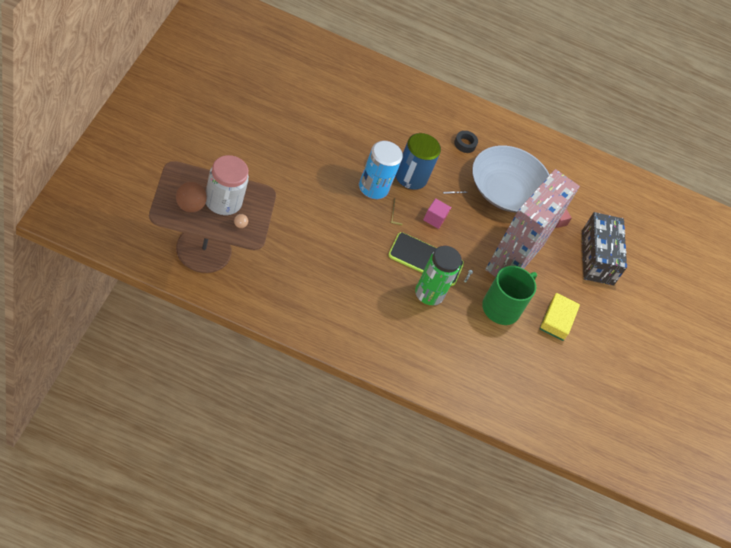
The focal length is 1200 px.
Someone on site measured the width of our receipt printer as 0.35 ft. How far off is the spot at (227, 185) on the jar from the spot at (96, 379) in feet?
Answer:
Around 4.1 ft.
